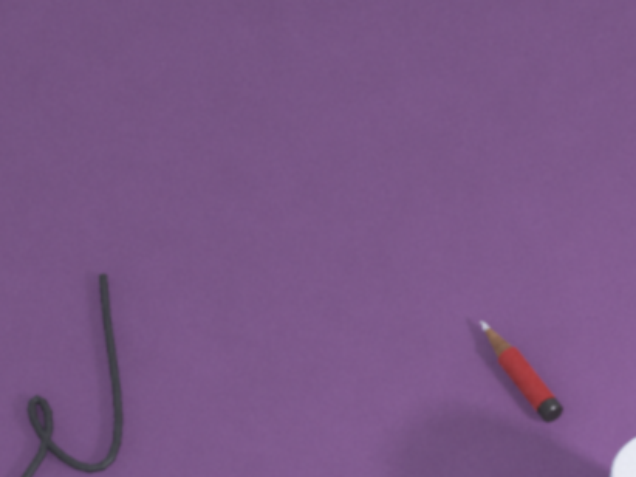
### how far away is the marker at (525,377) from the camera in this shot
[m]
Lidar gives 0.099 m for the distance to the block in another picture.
about 2.9 m

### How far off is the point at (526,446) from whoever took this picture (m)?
about 2.88 m

